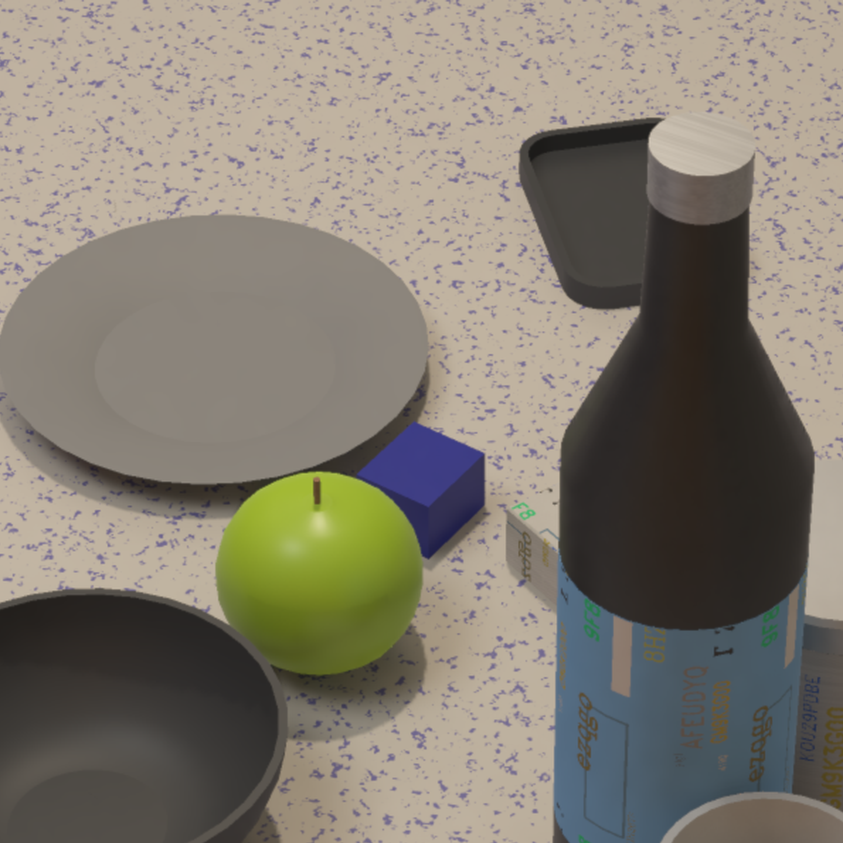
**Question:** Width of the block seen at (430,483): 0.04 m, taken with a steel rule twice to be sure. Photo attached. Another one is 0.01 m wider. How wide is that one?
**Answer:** 0.05 m

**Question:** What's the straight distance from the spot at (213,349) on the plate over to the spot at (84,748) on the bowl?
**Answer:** roughly 0.22 m

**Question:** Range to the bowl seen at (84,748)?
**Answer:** roughly 1.45 m

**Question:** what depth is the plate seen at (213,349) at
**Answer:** roughly 1.61 m

